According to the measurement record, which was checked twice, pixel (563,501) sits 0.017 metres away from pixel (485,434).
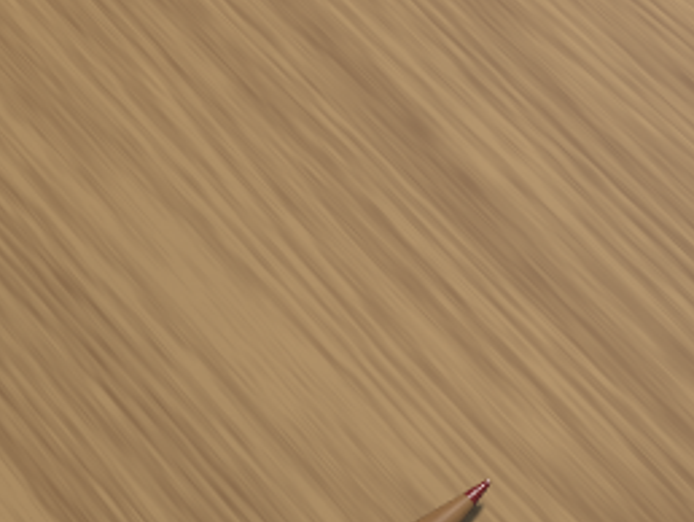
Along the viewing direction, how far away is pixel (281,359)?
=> 0.255 metres
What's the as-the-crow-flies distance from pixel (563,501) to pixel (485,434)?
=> 0.017 metres
